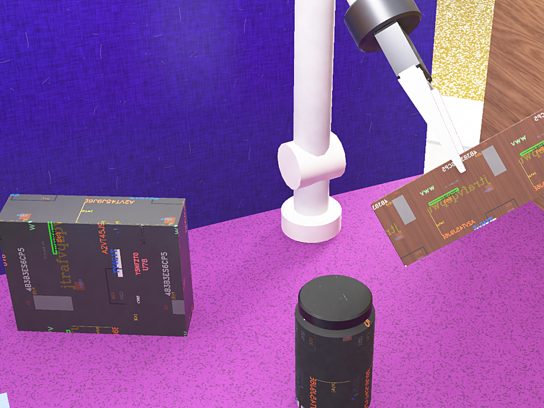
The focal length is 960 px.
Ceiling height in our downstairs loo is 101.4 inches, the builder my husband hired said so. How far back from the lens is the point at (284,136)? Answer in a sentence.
I'd say 61.2 inches.

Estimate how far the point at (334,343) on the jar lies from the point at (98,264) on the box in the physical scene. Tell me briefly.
~11.9 inches

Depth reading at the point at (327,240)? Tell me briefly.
Estimated at 51.2 inches.

